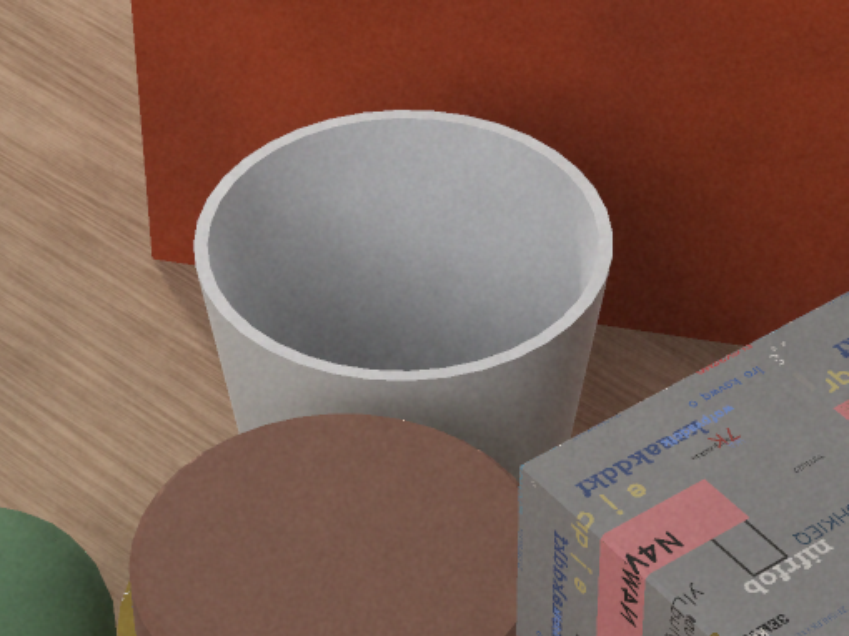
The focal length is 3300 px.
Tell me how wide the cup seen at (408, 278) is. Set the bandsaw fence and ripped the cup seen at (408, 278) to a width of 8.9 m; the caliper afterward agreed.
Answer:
It looks closer to 8.9cm, so I'd double-check that 8.9 m.
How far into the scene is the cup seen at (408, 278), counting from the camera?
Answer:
Roughly 77.3cm.
